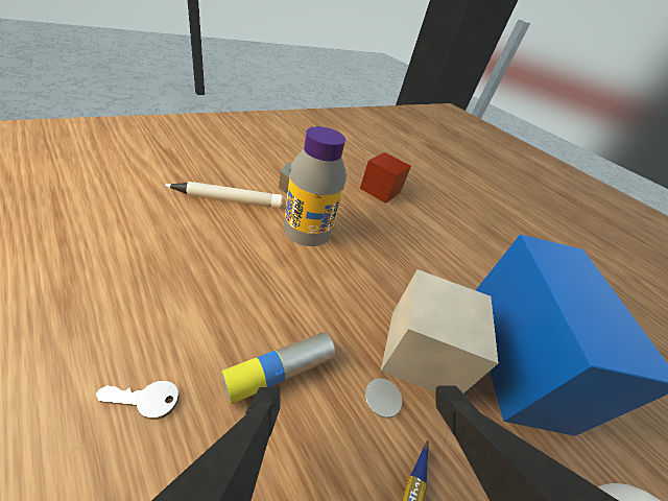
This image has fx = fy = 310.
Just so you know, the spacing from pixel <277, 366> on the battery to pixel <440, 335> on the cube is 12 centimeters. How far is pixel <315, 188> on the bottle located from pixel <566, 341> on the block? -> 23.5 centimeters.
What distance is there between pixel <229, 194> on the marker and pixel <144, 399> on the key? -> 23.7 centimeters.
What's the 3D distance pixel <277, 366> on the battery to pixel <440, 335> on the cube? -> 12 centimeters.
